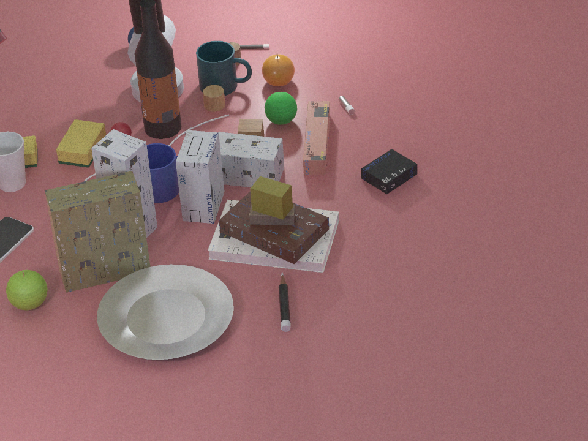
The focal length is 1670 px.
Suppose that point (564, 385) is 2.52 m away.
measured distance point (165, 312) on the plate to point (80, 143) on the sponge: 0.45 m.
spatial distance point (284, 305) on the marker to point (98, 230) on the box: 0.32 m.
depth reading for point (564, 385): 2.52 m.
